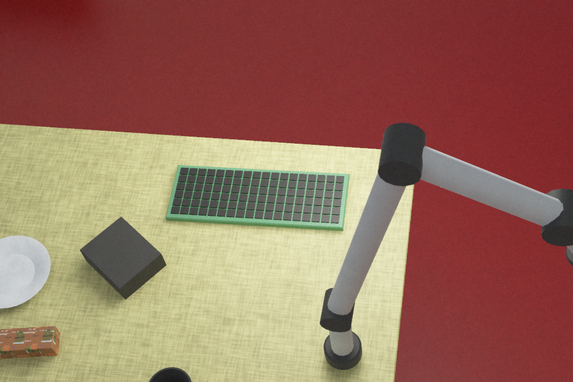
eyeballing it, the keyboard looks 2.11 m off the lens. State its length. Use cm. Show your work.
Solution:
Distance ≈ 181.2 cm
Opposite edges: (171, 192), (346, 202)
Size in the image = √((346 - 171)² + (202 - 192)²) = 175 px
Focal length ≈ 900 px
Actual size = distance · size in the image / focal length = 181.2 · 175 / 900 = 35.2 cm
